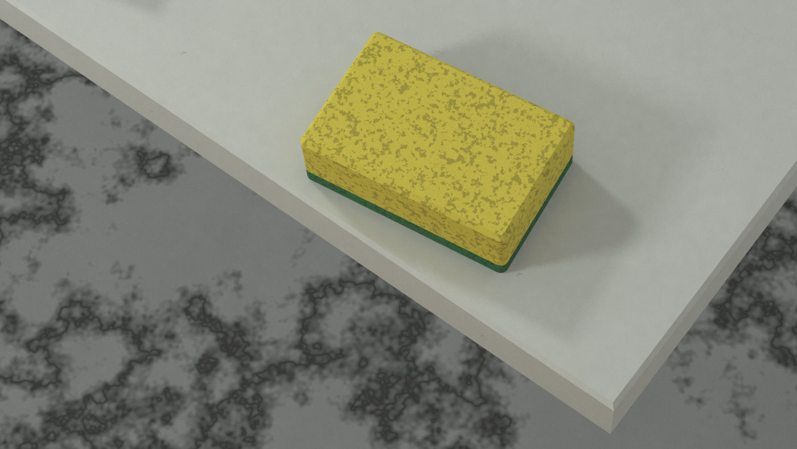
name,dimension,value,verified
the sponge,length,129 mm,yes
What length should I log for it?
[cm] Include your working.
Real size = 12.9 cm (from the question)
There's nothing to calculate: the length is 12.9 cm.
